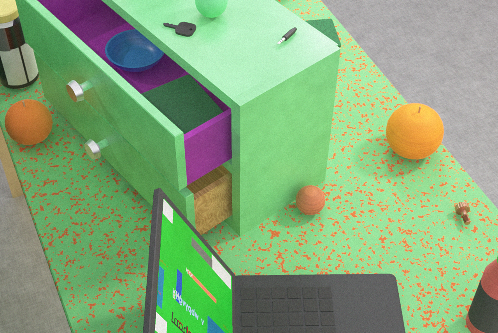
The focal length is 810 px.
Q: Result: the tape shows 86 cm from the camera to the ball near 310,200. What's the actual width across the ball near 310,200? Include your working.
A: Distance ≈ 86.0 cm, as given
Edge pixels: (295, 200), (325, 200)
Size in the image = 325 − 295 = 30 px
True size = distance × size in the image ÷ focal length = 86.0 × 30 ÷ 810 = 3.2 cm
